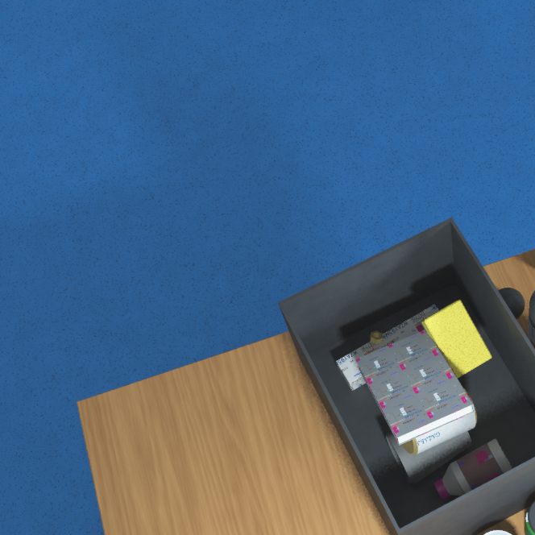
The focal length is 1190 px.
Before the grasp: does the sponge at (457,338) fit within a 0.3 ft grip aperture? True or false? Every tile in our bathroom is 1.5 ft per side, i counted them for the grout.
true
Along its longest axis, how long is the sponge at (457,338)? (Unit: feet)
around 0.3 ft
